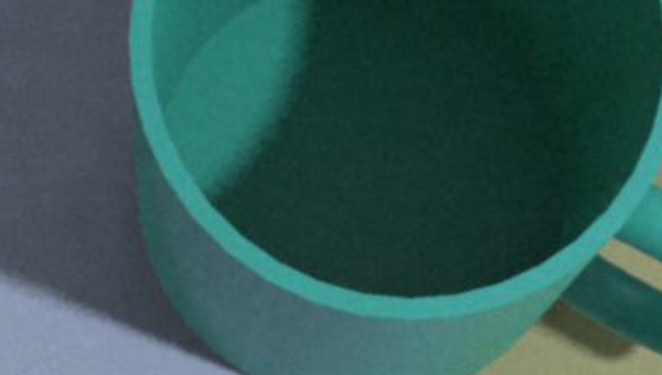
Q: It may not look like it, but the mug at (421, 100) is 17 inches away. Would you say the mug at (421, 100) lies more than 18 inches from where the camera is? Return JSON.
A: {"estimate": false}
